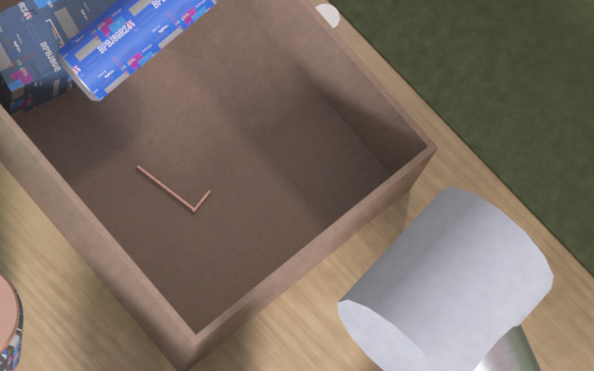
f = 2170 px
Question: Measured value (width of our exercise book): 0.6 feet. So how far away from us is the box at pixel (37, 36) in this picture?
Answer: 5.9 feet

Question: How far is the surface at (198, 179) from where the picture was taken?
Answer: 6.1 feet

